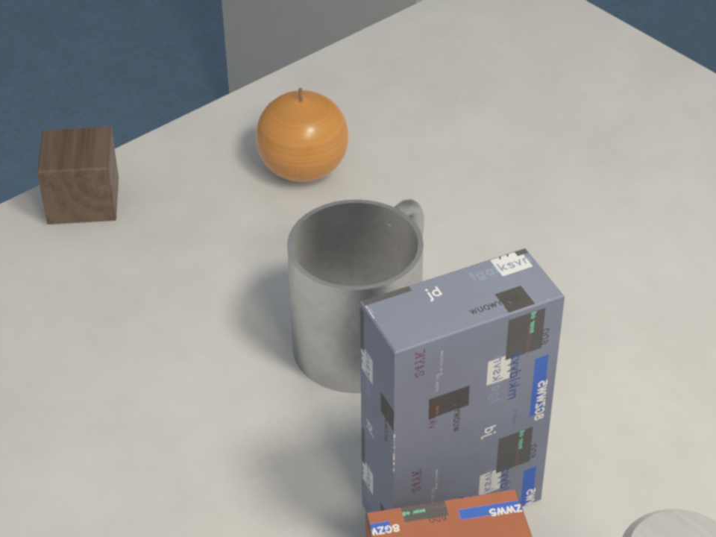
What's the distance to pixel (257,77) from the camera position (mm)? 2333mm
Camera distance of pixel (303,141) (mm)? 983mm
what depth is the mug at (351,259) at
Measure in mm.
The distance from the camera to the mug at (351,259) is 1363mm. 1363mm
